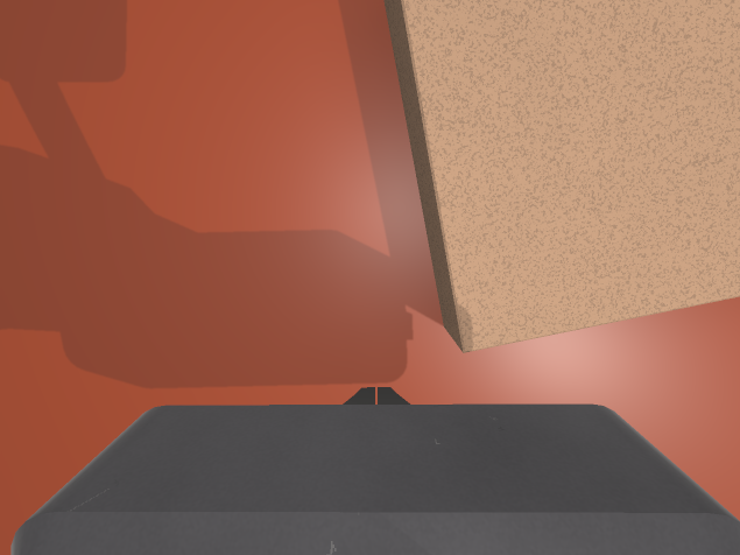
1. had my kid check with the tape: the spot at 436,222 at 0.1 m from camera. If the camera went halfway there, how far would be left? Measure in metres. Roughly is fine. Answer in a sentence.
That would be 0.05 m.
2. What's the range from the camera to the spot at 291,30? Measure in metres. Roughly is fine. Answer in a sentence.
It's 0.11 m away.
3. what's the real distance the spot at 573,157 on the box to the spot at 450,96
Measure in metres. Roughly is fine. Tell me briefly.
0.04 m
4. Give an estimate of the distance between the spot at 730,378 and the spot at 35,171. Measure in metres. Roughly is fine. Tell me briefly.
0.26 m
